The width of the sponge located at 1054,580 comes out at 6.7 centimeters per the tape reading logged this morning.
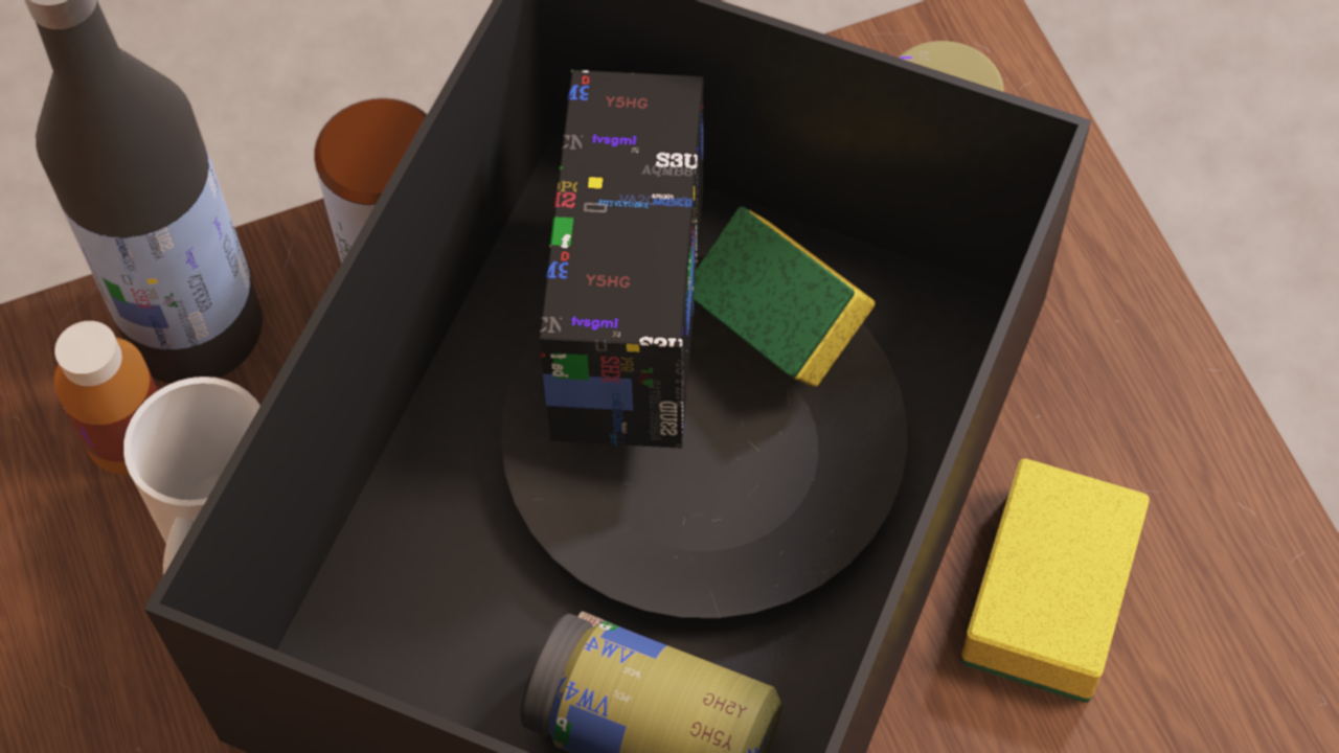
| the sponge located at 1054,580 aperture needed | 6.7 centimeters. |
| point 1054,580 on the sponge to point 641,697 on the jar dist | 21.6 centimeters. |
